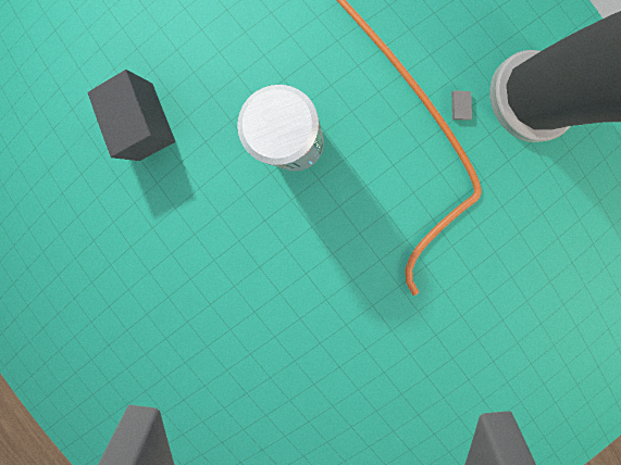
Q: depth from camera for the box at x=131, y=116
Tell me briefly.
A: I'd say 14.2 in.
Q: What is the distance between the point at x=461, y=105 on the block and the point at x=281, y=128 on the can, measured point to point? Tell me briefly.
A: Approximately 7.9 in.
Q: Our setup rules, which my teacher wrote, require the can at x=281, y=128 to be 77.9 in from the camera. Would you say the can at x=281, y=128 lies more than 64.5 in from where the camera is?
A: No
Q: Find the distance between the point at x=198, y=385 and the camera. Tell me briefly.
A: Somewhere near 17.7 in.
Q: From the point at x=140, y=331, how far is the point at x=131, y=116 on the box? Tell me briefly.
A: About 8.7 in.
